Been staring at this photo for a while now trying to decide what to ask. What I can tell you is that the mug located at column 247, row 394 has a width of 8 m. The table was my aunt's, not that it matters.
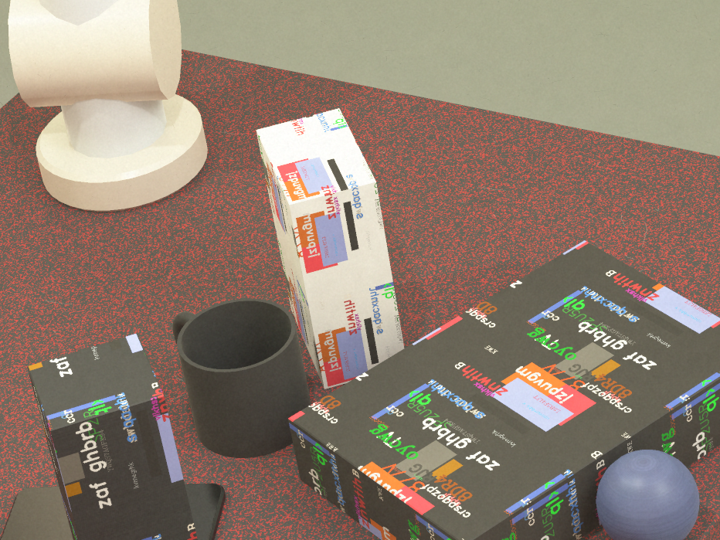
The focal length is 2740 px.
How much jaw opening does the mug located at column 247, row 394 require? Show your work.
8 m can't be right, so I'll go by the picture.
Depth: about 190.2 cm
Edge pixels: (187, 392), (302, 364)
Apparent span = sqrt((302 - 187)^2 + (392 - 364)^2) = 118 px
Real span = depth * apparent span / focal length = 190.2 * 118 / 2740 = 8.2 cm
